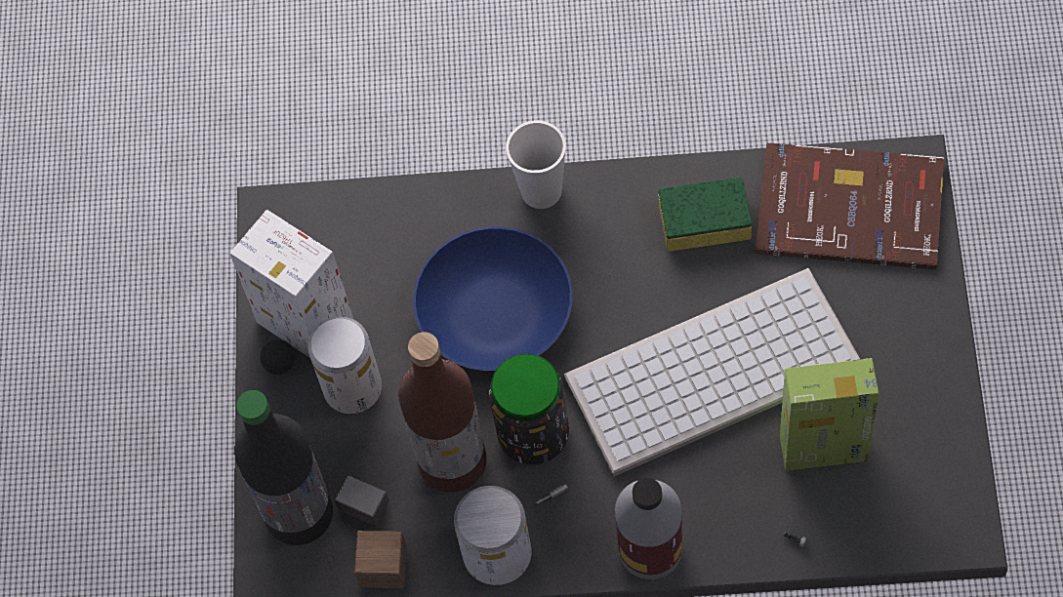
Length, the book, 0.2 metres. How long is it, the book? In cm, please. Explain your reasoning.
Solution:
Actual span ≈ 20.0 cm (your figure)
There's nothing to calculate: the length is 20.0 cm.
